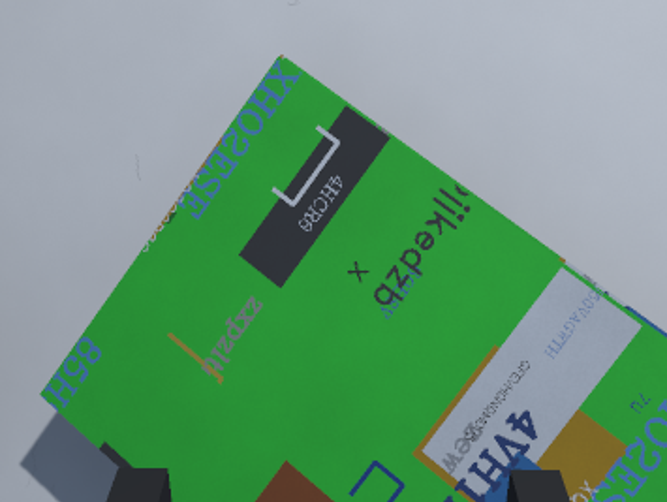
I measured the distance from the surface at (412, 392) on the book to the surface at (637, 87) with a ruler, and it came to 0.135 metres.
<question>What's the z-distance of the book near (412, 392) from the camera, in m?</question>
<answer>That's 0.25 metres.</answer>
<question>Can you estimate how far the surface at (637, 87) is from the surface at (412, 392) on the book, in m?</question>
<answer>You said it's 0.135 metres.</answer>
